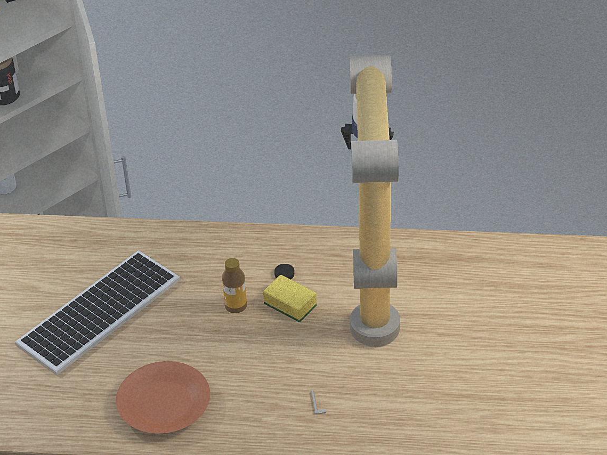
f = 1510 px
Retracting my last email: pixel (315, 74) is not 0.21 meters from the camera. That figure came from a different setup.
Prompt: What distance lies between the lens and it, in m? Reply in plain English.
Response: The distance between the lens and pixel (315, 74) is 5.13 meters.

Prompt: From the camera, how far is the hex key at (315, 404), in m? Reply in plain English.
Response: The distance from the camera to the hex key at (315, 404) is 3.01 meters.

